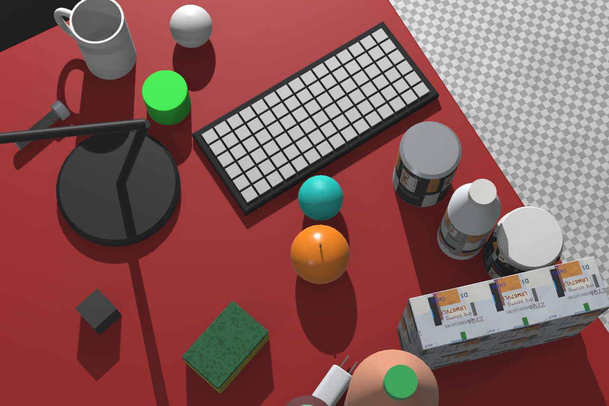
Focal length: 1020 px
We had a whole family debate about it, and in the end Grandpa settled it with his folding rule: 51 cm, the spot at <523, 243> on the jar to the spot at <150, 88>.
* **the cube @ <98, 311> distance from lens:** 122 cm
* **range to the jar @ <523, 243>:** 119 cm
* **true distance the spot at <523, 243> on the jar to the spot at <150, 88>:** 51 cm
